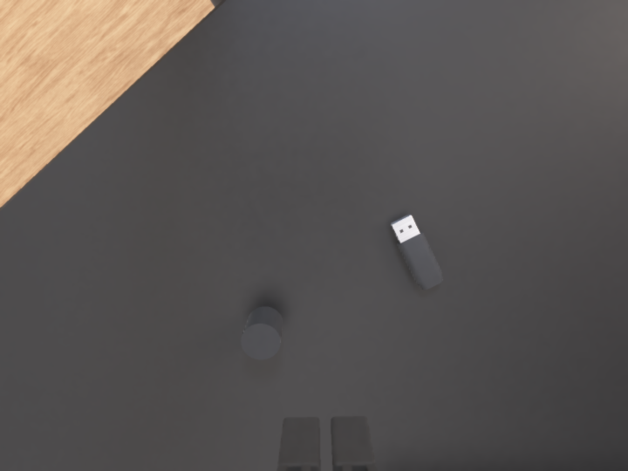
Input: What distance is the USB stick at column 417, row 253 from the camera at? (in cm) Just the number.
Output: 21.9
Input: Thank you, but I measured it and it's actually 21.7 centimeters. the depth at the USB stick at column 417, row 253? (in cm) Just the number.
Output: 21.7
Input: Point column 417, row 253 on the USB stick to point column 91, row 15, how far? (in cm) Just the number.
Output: 117.5
